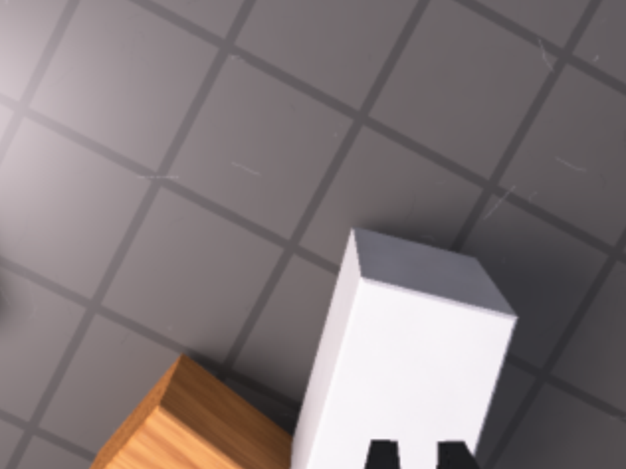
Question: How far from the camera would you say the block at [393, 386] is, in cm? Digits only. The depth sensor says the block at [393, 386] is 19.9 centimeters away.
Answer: 19.9

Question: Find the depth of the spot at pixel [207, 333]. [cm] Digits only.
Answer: 25.6

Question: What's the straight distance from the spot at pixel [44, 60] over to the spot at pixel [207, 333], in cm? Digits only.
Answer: 9.8

